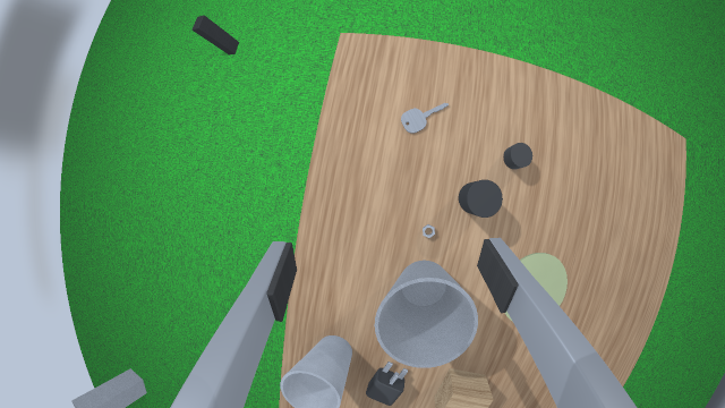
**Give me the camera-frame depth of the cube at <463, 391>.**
24.3 centimetres

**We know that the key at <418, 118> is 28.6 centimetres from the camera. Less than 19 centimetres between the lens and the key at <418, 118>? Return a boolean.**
false

